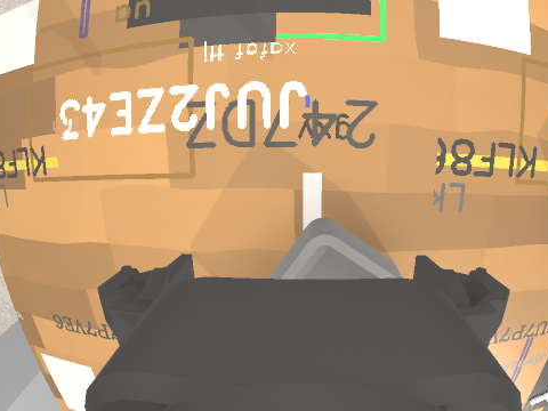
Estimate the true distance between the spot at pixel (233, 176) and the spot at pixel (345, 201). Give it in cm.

~7.1cm

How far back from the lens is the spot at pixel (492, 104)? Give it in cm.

~17.7cm

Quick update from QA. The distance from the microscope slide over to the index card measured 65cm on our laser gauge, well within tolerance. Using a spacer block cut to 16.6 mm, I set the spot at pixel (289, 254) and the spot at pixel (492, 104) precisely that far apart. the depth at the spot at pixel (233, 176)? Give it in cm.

~20.7cm

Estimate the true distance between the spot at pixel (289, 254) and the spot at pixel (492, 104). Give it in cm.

That 16.6 mm doesn't fit this picture. I'd estimate 16.6cm.

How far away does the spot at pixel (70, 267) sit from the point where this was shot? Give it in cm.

~24cm

